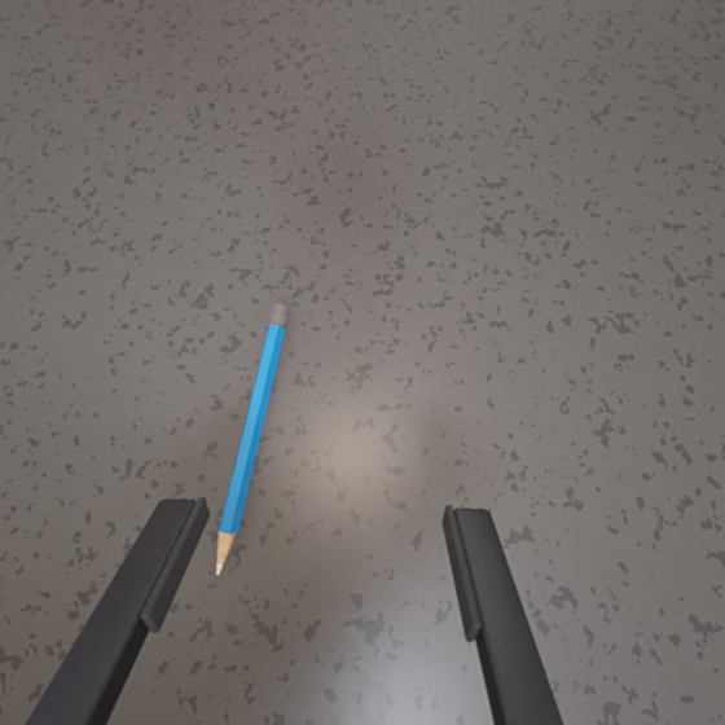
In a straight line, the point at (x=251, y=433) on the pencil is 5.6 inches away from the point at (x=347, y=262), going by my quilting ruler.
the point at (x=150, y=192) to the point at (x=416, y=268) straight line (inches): 9.1
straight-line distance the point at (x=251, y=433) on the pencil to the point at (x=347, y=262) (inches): 5.6
